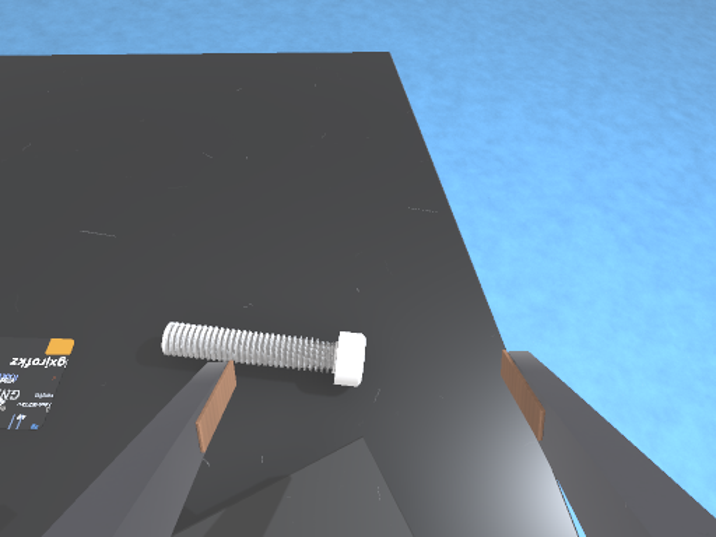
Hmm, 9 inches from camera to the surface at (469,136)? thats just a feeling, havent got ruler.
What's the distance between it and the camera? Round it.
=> 64 inches
